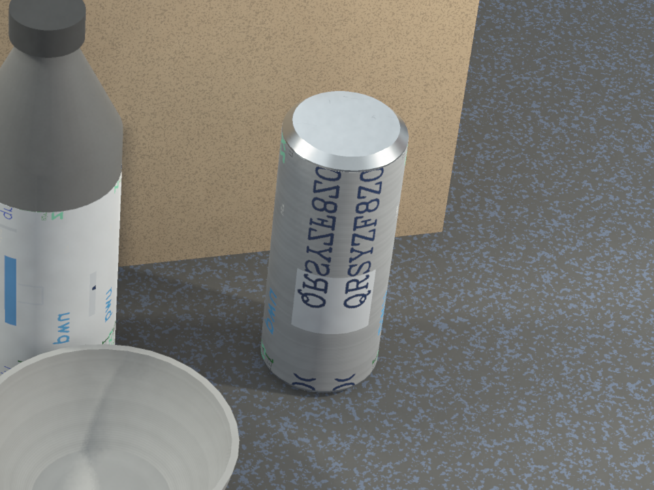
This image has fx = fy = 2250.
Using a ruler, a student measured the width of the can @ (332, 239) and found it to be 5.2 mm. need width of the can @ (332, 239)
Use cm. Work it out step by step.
5.2 mm can't be right, so I'll go by the picture.
Depth ~ 96.4 cm
Edge pixels: (272, 233), (392, 250)
Span in the image = sqrt((392 - 272)**2 + (250 - 233)**2) = 121 px
Real span = depth * span in the image / focal length = 96.4 * 121 / 2250 = 5.2 cm
